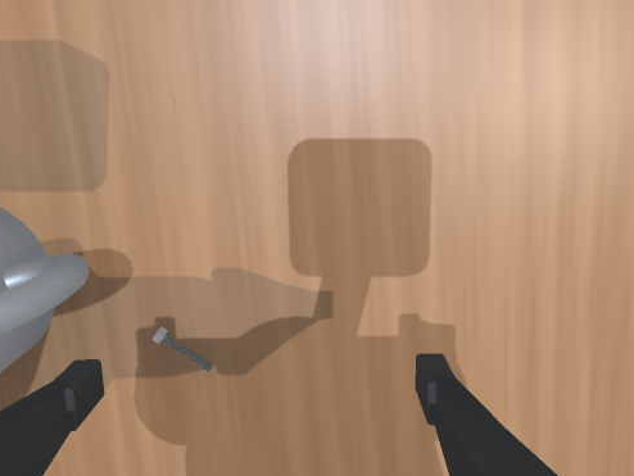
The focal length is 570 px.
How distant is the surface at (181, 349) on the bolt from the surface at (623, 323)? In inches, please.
approximately 6.7 inches
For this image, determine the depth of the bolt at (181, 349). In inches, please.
approximately 8.8 inches
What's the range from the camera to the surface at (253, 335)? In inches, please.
approximately 8.8 inches
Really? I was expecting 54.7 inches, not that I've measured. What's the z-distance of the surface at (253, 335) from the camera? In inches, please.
approximately 8.8 inches
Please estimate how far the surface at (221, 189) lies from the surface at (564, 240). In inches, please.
approximately 5.1 inches
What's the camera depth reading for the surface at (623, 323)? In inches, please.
approximately 8.5 inches
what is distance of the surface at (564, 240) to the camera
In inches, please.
approximately 8.3 inches
